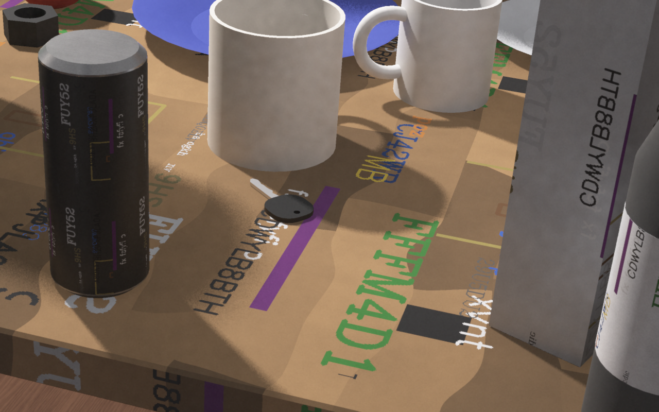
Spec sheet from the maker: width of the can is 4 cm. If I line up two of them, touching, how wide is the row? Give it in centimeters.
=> 8 cm
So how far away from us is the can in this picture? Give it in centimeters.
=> 46 cm
